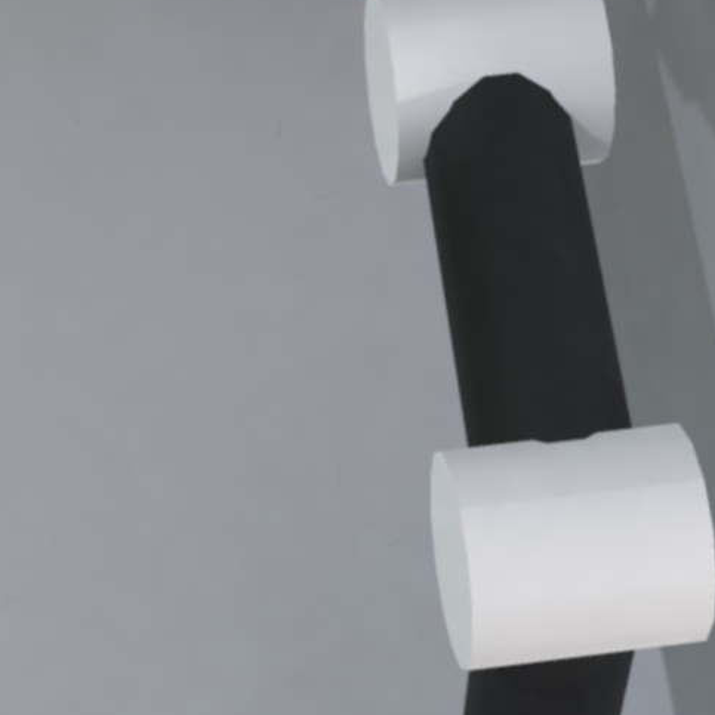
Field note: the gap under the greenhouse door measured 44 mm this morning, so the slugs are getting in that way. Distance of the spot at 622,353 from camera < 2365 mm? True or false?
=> true
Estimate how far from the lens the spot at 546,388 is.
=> about 1074 mm
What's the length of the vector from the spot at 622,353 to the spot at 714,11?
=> about 399 mm
